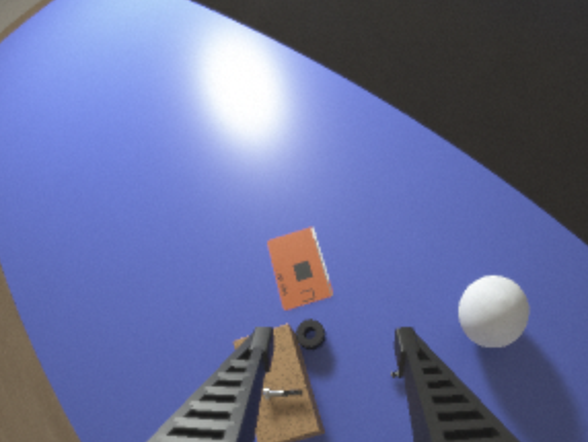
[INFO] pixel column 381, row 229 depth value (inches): 18.1
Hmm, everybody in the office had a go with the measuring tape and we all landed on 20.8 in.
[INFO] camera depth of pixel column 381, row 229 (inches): 20.8
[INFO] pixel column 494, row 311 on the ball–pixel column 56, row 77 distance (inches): 41.2
